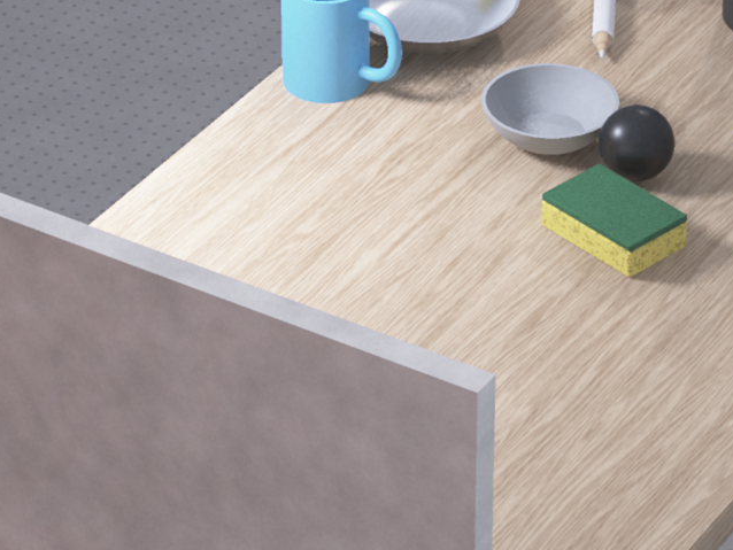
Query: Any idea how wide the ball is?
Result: Approx. 0.06m.
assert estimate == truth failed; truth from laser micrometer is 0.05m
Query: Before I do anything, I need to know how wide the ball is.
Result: 0.05m.
